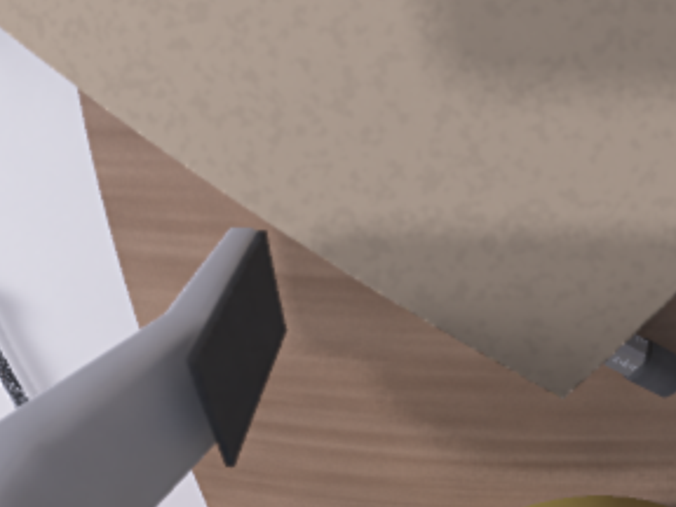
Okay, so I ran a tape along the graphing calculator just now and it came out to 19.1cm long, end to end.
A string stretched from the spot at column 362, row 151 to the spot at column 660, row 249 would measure 3.7cm.
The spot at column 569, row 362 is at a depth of 8.9cm.
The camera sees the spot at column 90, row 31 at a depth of 8cm.
